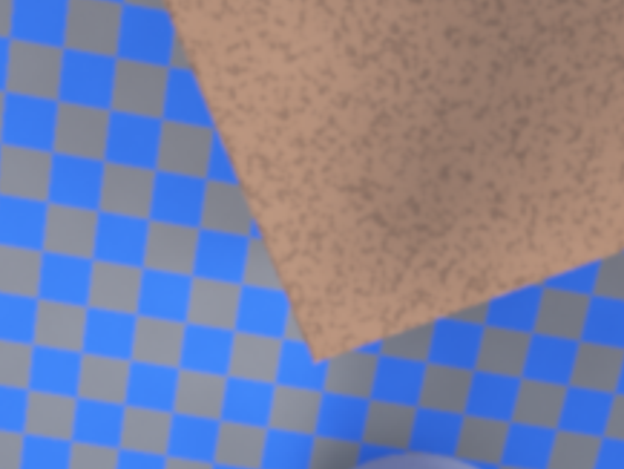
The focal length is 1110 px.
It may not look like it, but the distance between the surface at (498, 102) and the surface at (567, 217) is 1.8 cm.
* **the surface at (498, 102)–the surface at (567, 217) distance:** 1.8 cm
